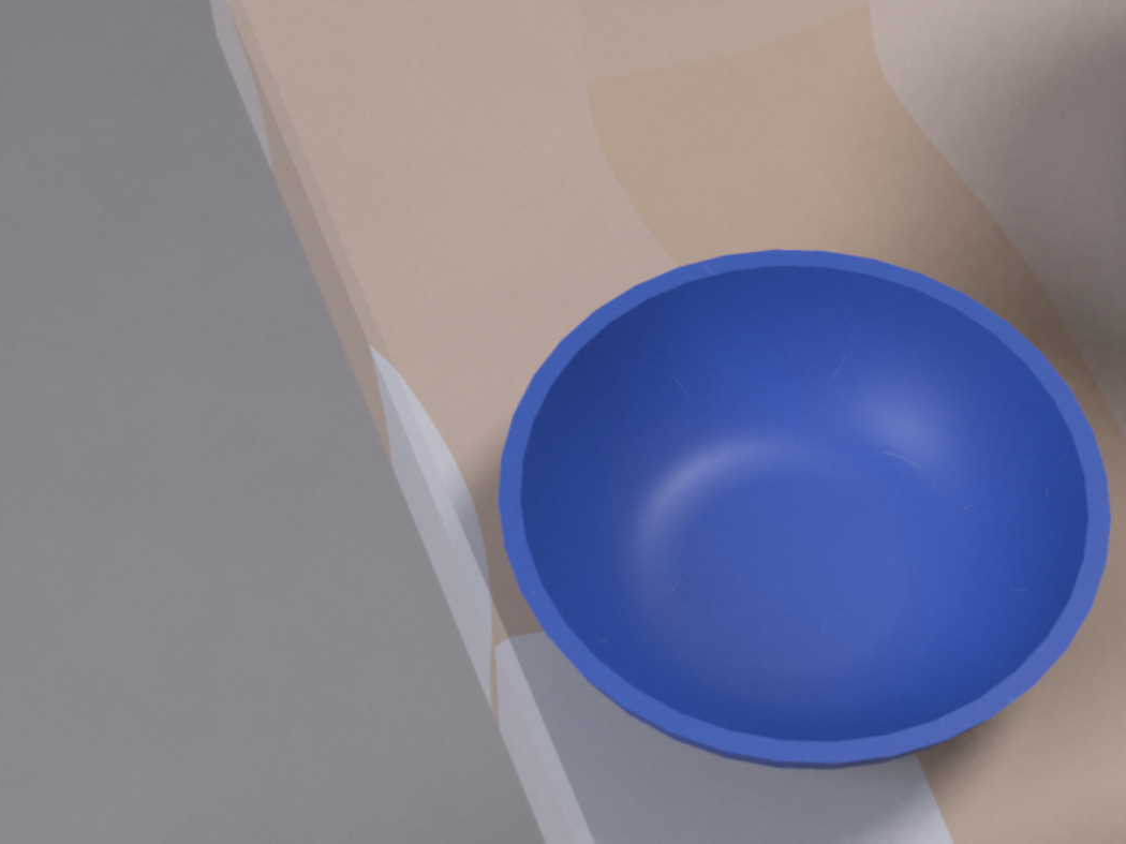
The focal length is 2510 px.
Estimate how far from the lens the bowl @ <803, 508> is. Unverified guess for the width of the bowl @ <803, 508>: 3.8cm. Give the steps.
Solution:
Actual span ≈ 8.2 cm
Edge pixels: (498, 489), (1109, 530)
Apparent span = √((1109 − 498)² + (530 − 489)²) = 612 px
Distance from the camera = focal length × actual span / apparent span = 2510 × 8.2 / 612 = 33.6 cm
